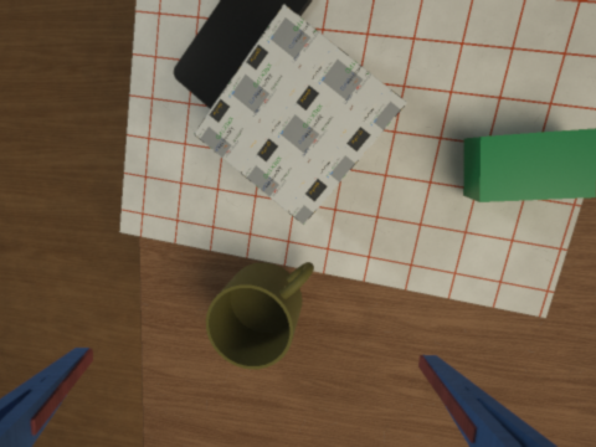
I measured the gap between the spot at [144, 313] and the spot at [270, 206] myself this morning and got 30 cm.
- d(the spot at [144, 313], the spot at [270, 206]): 30 cm
